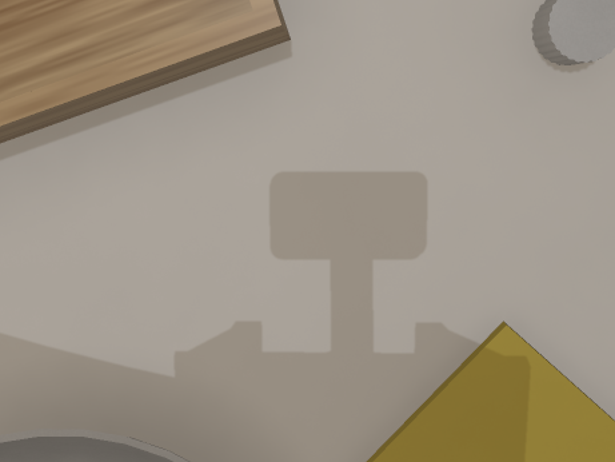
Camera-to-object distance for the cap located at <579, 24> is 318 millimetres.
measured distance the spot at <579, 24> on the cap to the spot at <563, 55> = 13 millimetres.
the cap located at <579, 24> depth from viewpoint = 318 millimetres.
